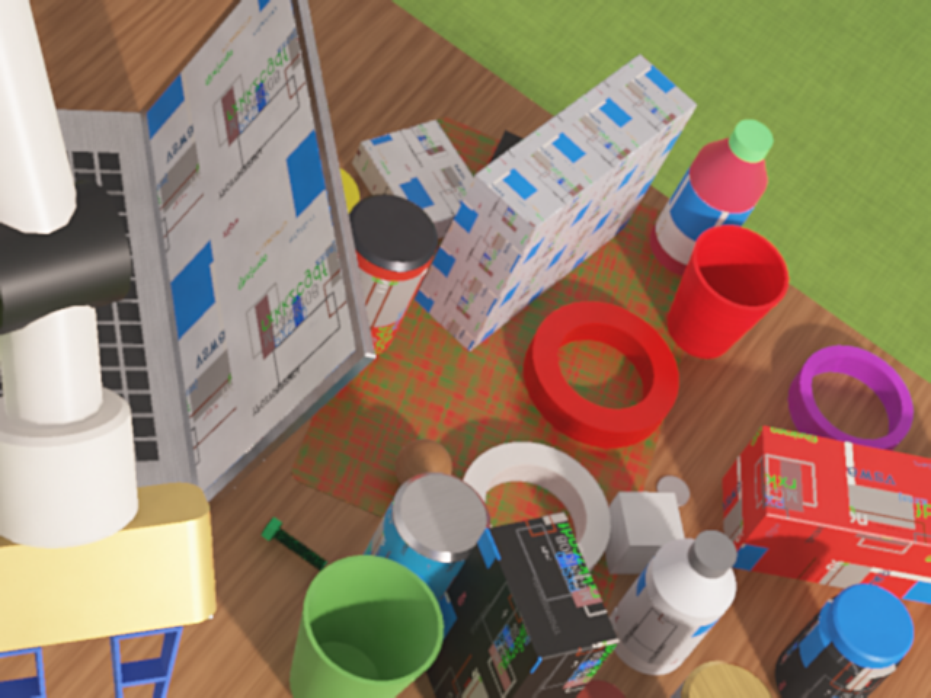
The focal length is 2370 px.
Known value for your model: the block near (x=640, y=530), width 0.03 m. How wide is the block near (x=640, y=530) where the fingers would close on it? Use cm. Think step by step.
Real size ~ 3.0 cm (your figure)
Answer: 3.0 cm
